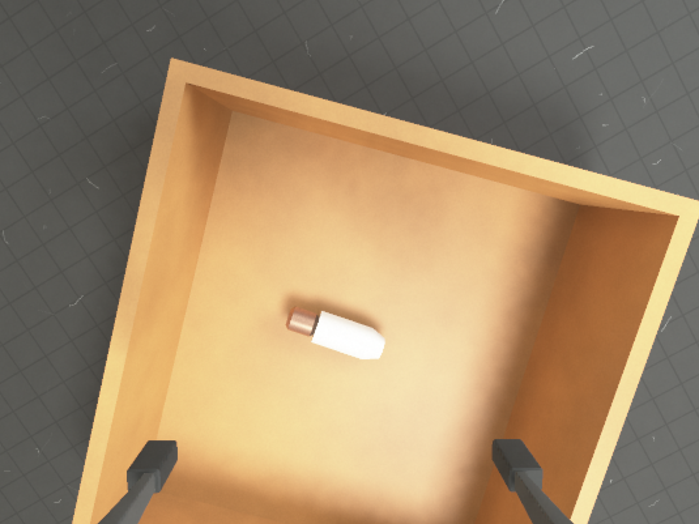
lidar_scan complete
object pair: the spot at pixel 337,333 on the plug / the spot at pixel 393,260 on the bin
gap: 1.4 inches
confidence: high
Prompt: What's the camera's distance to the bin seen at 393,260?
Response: 7.6 inches

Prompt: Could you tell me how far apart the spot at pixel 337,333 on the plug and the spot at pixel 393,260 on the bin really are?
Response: 1.4 inches

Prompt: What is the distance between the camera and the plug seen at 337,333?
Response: 7.3 inches

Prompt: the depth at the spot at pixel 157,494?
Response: 8.1 inches

